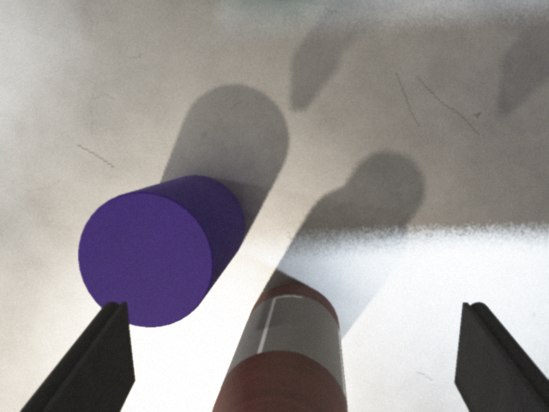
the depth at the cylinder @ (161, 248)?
approximately 6.2 inches

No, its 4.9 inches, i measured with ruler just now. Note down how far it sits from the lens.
4.9 inches

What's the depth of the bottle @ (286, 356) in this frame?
approximately 4.7 inches

